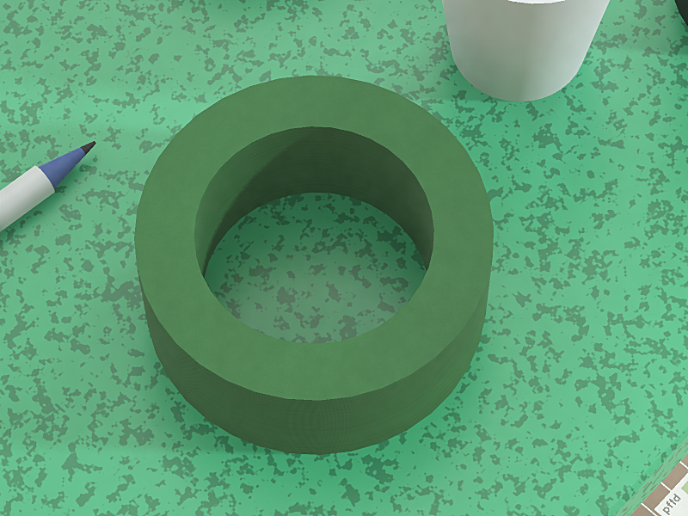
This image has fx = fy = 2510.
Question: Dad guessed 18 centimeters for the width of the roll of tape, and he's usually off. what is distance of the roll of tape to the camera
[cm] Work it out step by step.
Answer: True size: about 11.2 cm
Edges: (136, 256), (490, 273)
Apparent size = sqrt((490 - 136)^2 + (273 - 256)^2) = 354 px
Distance = focal length * true size / apparent size = 2510 * 11.2 / 354 = 79.4 cm
